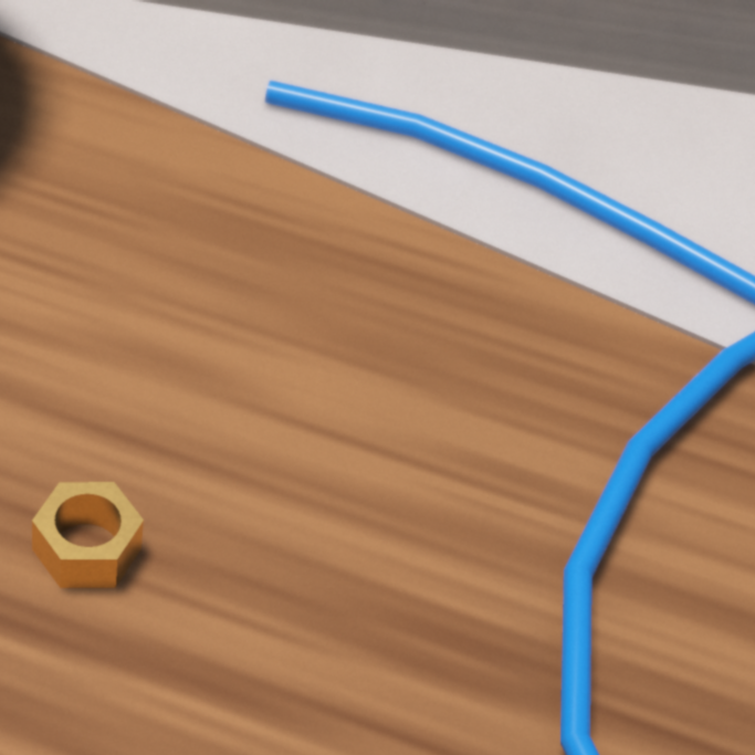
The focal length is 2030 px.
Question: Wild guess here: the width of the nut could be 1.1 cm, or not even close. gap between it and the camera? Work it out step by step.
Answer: True size ≈ 1.4 cm
Edge pixels: (32, 535), (142, 535)
Size in pixels = 142 - 32 = 110 px
Distance = focal length · true size / size in pixels = 2030 · 1.4 / 110 = 25.8 cm
